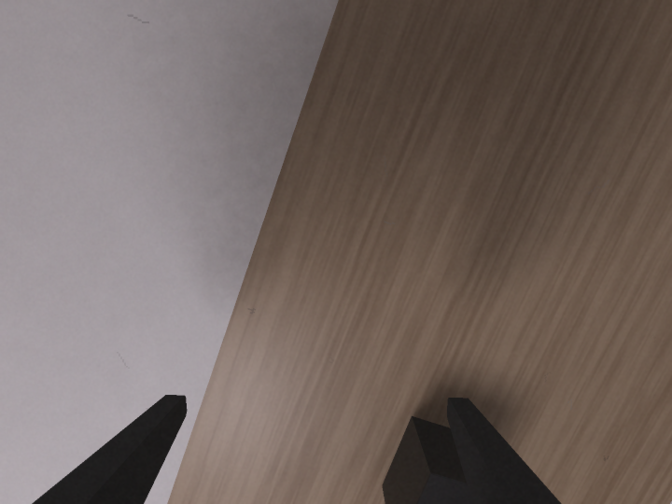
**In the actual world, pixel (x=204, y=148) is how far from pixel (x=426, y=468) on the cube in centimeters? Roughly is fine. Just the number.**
15

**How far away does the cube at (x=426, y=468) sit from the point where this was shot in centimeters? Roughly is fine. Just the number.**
17

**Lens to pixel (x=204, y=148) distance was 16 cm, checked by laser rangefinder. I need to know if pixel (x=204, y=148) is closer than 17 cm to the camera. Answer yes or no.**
yes

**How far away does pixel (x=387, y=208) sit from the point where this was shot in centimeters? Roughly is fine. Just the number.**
17

